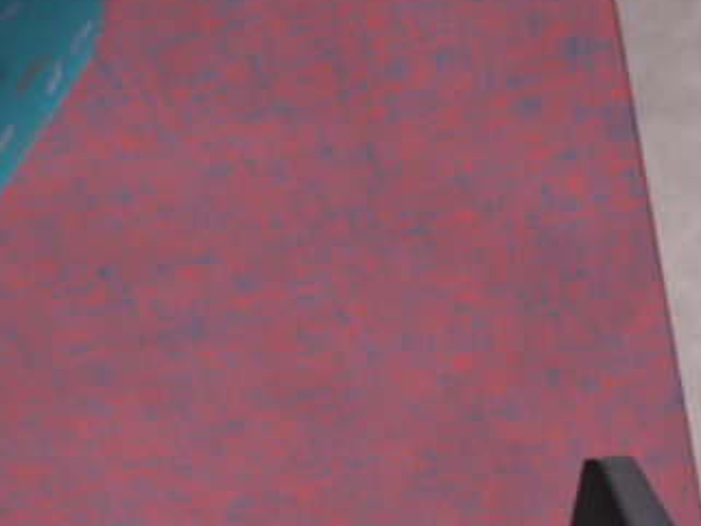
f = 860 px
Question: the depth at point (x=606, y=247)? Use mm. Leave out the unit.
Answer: 295

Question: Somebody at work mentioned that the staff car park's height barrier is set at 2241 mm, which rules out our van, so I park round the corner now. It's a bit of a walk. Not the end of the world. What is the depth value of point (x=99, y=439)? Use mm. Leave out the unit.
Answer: 341

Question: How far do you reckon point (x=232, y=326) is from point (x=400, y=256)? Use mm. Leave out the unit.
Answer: 67

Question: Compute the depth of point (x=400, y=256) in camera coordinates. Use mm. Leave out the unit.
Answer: 296

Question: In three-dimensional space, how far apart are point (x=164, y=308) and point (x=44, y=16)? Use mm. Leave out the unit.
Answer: 133

